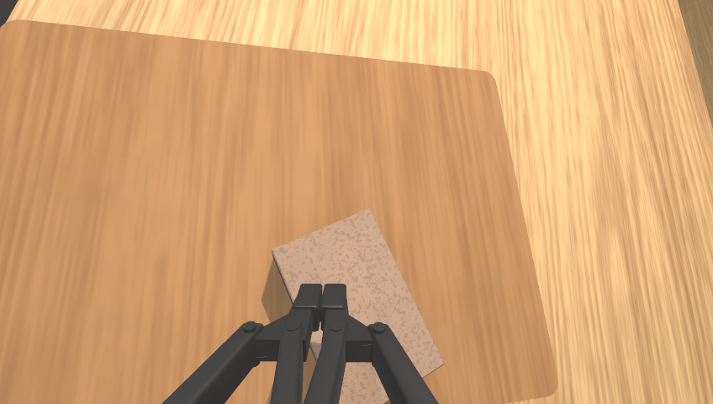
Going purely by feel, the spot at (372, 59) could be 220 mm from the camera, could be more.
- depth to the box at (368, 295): 182 mm
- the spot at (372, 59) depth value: 283 mm
